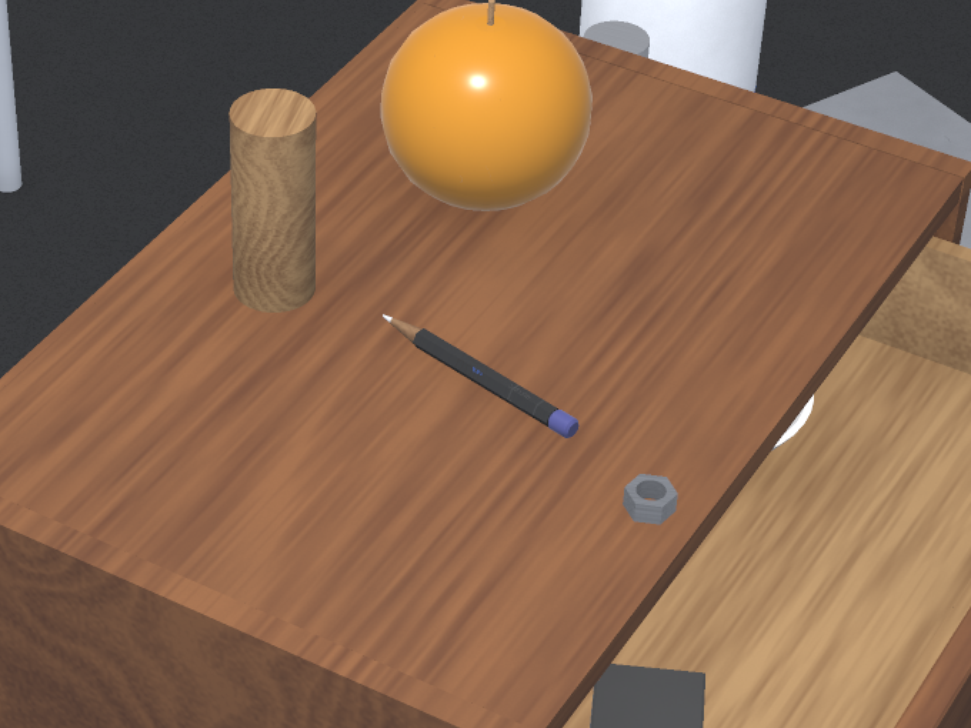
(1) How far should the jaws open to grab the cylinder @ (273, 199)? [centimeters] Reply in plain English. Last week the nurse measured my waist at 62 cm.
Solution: The width across the cylinder @ (273, 199) works out to 3.1 cm.
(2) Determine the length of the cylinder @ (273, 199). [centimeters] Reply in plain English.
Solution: The overall length of the cylinder @ (273, 199) works out to 8.6 cm.
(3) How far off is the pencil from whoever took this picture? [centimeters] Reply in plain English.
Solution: Seen from the camera, the pencil lies at a depth of 100.6 cm.
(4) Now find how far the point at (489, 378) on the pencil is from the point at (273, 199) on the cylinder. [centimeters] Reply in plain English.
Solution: In the real scene, the point at (273, 199) on the cylinder and the point at (489, 378) on the pencil are separated by 10.3 cm, point to point.
